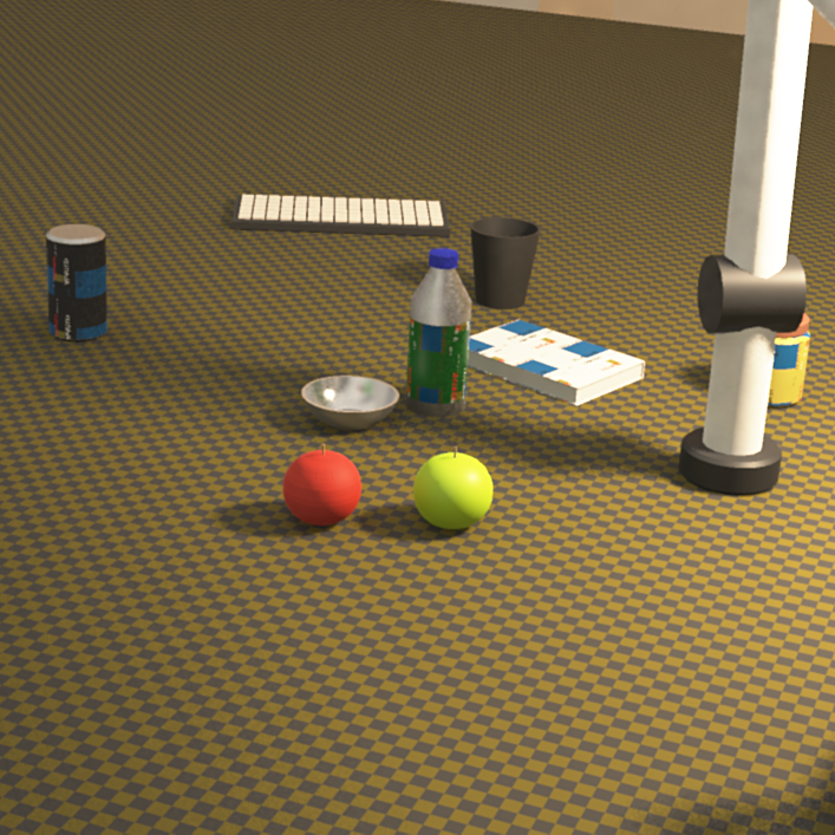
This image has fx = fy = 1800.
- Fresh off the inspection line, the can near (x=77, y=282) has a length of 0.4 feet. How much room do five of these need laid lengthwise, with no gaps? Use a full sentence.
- That would be 2 feet.
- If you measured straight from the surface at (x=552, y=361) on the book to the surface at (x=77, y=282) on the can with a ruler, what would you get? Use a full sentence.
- As the crow flies, the surface at (x=552, y=361) on the book to the surface at (x=77, y=282) on the can is 1.6 feet.
